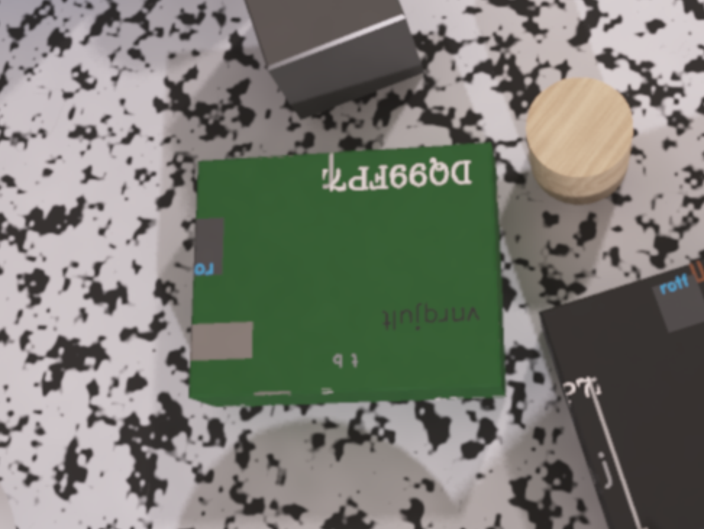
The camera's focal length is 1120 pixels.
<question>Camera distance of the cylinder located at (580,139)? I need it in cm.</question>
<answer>32</answer>
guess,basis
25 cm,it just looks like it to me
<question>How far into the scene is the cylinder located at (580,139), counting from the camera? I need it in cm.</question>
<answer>32</answer>
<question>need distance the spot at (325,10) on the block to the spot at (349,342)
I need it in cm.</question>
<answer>10</answer>
